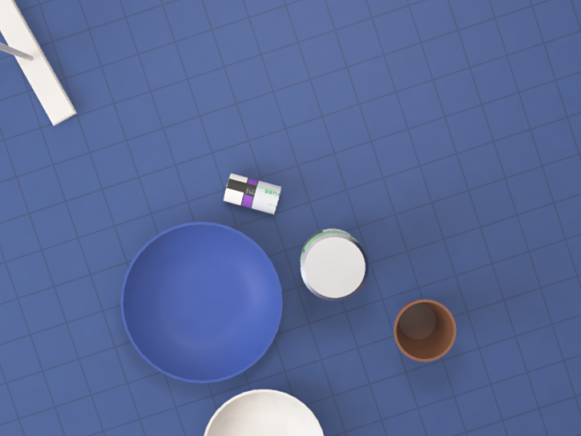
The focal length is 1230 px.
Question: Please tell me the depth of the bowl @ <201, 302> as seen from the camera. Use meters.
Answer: Around 1.44 metres.

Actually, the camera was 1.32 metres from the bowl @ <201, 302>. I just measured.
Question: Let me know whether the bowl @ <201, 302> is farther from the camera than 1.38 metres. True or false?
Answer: False.

